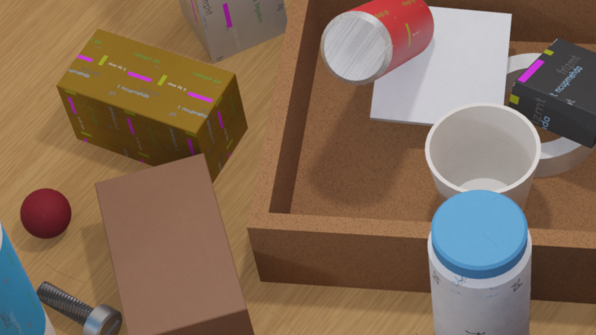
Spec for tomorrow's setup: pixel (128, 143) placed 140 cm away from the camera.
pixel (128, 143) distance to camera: 118 cm
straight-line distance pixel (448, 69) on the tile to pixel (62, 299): 35 cm
